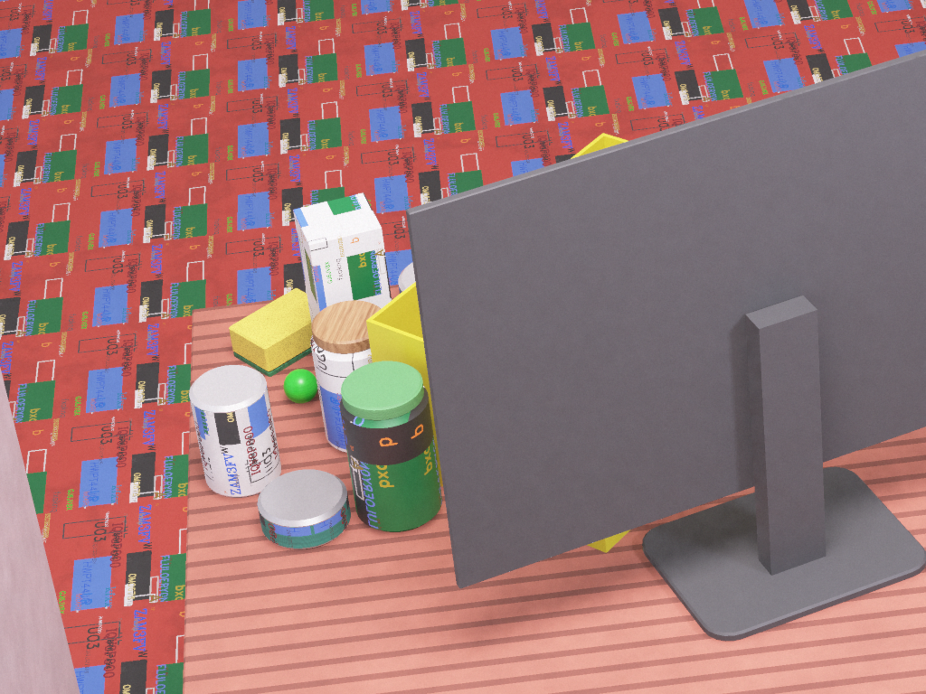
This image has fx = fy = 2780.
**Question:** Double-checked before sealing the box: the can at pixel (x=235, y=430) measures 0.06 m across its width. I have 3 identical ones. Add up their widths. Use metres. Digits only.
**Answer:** 0.18

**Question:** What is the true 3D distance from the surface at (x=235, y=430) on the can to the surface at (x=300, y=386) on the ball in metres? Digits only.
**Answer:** 0.13

